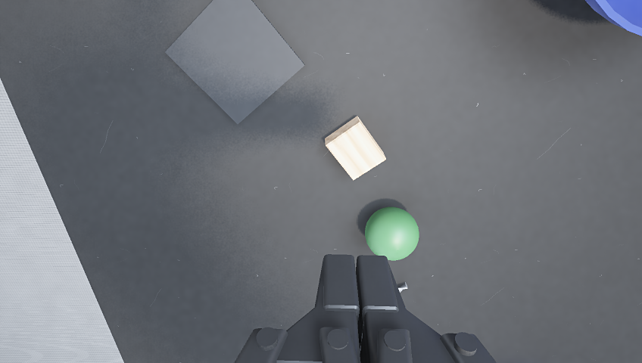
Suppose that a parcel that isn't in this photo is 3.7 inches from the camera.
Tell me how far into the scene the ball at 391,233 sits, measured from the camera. Approximately 9.8 inches
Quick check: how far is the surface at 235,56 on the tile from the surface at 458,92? Approximately 6.1 inches
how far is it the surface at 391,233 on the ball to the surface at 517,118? Approximately 5 inches
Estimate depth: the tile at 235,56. Approximately 8.6 inches
